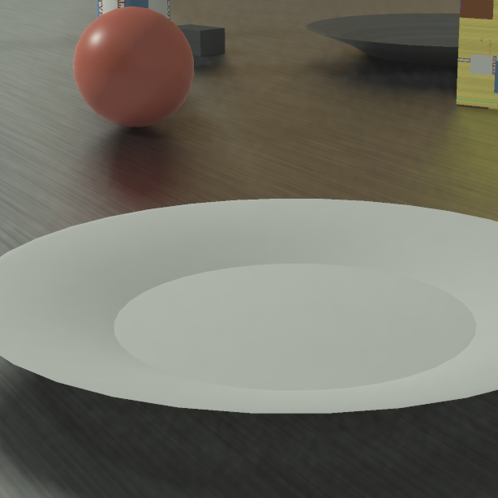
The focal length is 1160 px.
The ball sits 62 cm from the camera.
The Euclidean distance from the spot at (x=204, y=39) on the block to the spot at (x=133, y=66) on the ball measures 34 cm.
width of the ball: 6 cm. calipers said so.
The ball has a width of 6 cm.
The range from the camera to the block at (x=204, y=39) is 88 cm.
